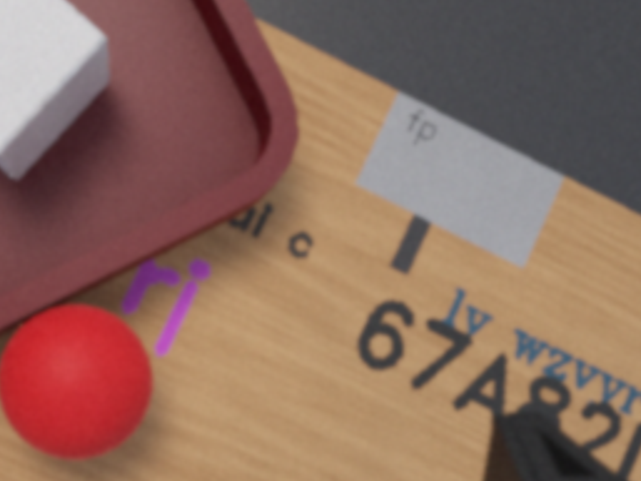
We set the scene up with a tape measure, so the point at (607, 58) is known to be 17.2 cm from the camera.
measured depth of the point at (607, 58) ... 17.2 cm.
